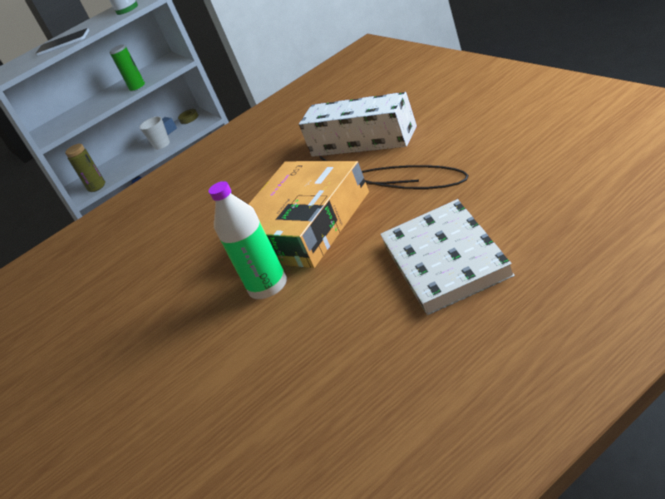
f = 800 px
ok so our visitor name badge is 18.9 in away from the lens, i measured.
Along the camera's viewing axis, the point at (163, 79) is 95.1 in out.
